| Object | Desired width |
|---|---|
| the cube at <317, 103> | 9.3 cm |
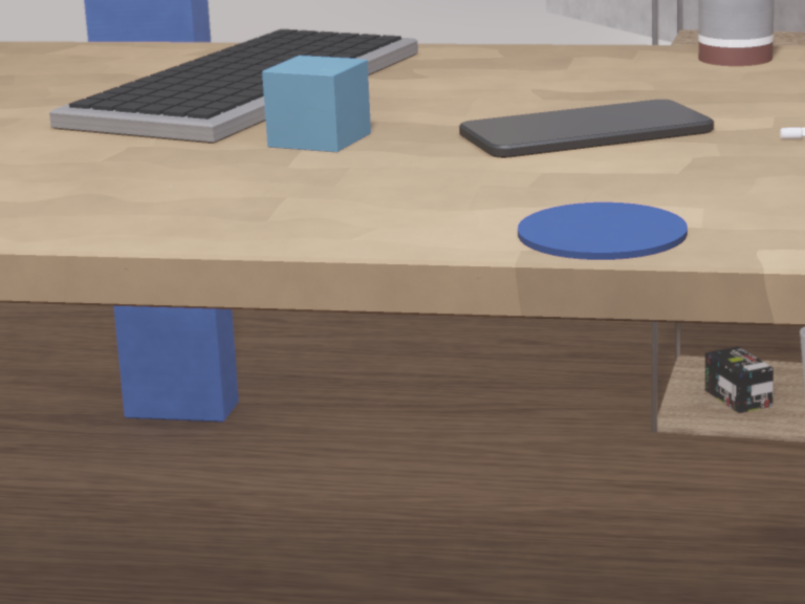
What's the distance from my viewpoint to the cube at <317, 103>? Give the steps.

Actual size: about 6.9 cm
Endpoints: (265, 106), (369, 101)
Size in pixels = sqrt((369 - 265)^2 + (106 - 101)^2) = 104 px
Focal length: about 1690 px
Depth = focal length * actual size / size in pixels = 1690 * 6.9 / 104 = 112.1 cm
